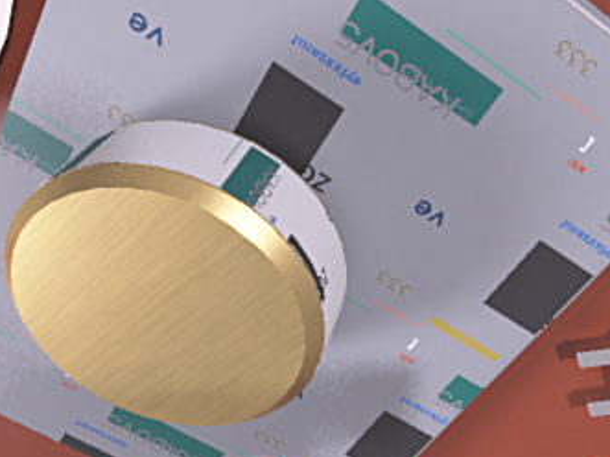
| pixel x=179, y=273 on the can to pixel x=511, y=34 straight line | 4 in |
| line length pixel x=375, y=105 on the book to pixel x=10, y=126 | 4 in |
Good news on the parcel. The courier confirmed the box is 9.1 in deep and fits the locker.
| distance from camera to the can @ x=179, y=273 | 8.2 in |
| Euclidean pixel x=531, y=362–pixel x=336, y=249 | 3.4 in |
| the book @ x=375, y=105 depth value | 8.2 in |
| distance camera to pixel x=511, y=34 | 7.4 in |
